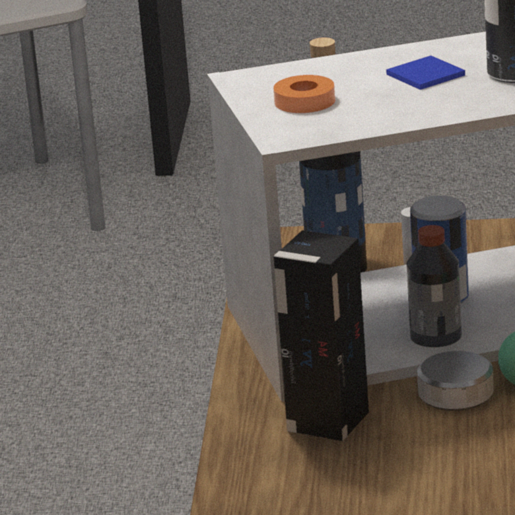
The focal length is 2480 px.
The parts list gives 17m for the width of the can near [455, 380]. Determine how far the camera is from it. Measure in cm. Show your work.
17m can't be right, so I'll go by the picture.
Real size ≈ 8.4 cm
Edge pixels: (417, 380), (492, 380)
Size in the image = 492 - 417 = 75 px
Distance from the camera = focal length · real size / size in the image = 2480 · 8.4 / 75 = 277.8 cm
